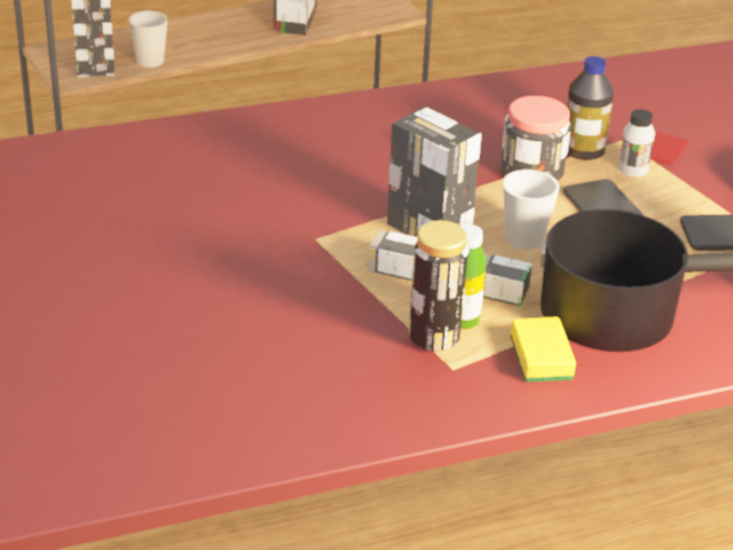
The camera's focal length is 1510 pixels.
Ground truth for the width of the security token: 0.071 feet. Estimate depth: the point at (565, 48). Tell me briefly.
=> 14.2 feet.
